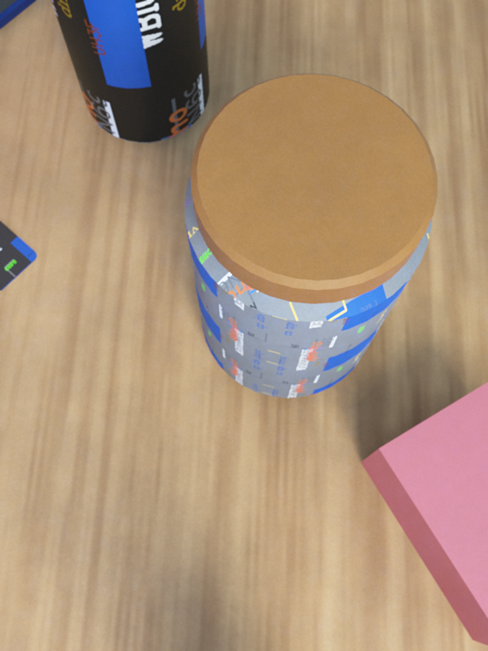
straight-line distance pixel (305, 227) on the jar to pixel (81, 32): 15 centimetres.
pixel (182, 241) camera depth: 33 centimetres.
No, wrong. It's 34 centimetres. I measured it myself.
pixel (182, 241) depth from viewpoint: 34 centimetres.
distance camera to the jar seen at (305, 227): 20 centimetres.
